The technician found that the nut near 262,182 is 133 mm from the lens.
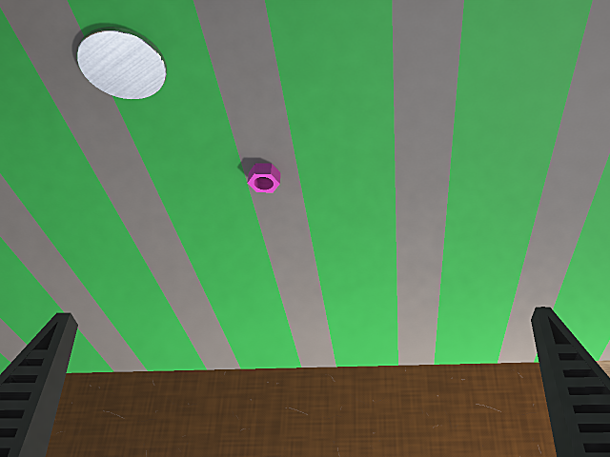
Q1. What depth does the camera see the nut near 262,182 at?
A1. 133 mm

